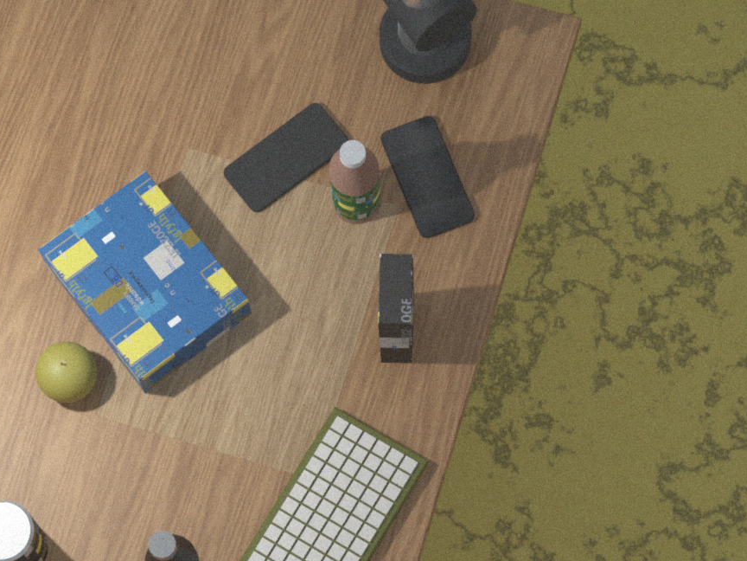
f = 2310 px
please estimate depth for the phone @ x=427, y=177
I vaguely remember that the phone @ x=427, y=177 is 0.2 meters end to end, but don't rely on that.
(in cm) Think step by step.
Physical span ≈ 14.8 cm
Edges: (405, 123), (450, 230)
Span in pixels = √((450 − 405)² + (230 − 123)²) = 116 px
Depth = focal length × physical span ÷ span in pixels = 2310 × 14.8 ÷ 116 = 294.7 cm
